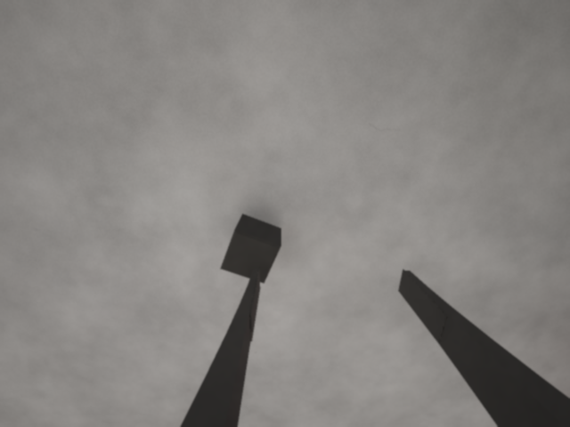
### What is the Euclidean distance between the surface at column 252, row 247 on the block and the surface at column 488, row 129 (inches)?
6.2 in

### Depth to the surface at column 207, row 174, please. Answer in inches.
5.6 in

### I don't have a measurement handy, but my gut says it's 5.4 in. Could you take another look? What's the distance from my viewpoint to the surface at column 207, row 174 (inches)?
5.6 in

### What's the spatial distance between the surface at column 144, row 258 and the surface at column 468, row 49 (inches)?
9.3 in

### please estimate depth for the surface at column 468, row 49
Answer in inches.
4.8 in

